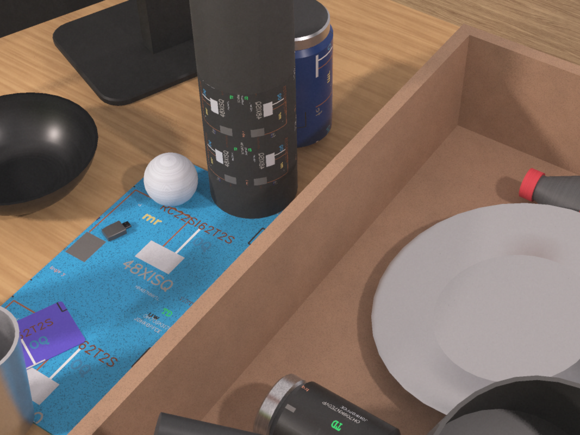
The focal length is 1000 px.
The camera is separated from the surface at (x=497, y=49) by 38.2 inches.
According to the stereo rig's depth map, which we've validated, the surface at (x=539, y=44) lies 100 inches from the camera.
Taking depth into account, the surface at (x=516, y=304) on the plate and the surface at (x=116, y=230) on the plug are 15 inches apart.
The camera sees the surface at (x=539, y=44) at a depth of 100 inches.
